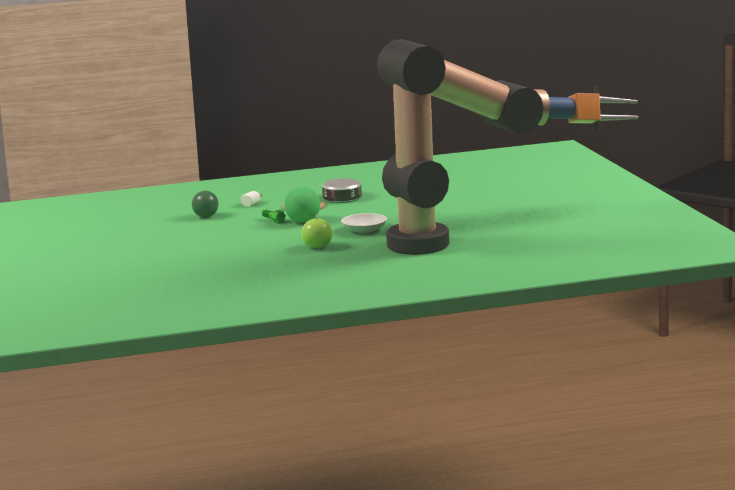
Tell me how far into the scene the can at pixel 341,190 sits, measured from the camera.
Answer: 3.77 meters
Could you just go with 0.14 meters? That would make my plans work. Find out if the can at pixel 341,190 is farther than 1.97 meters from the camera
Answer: yep
